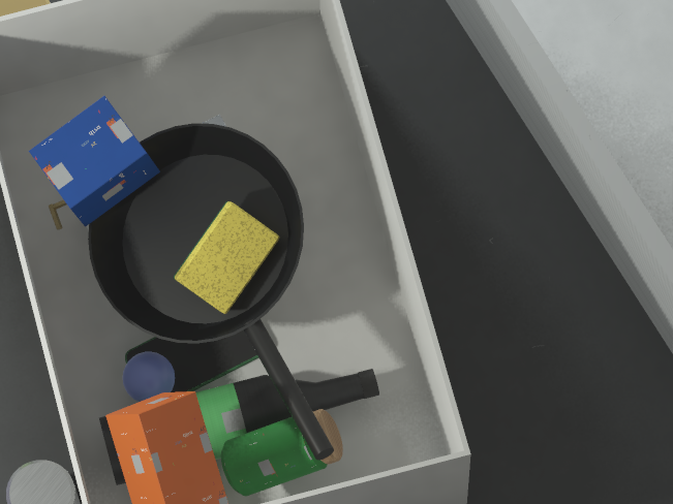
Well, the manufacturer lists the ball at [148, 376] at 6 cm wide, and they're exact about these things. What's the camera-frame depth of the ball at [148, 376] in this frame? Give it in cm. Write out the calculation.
True size ≈ 6.0 cm (given)
Edges: (123, 382), (172, 367)
Apparent size = √((172 − 123)² + (382 − 367)²) = 51 px
Focal length ≈ 3820 px
Distance from the camera = focal length × true size / apparent size = 3820 × 6.0 / 51 = 449.4 cm
